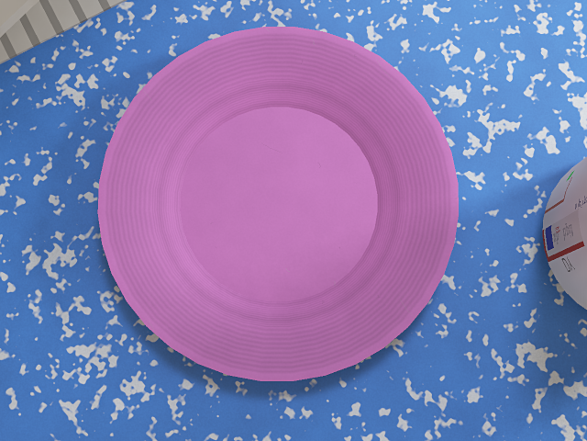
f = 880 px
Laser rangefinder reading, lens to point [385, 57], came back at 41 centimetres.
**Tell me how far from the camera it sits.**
41 centimetres.

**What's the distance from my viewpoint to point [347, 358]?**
37.3 centimetres.

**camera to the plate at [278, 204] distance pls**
39.5 centimetres.

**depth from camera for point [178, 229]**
39.3 centimetres.

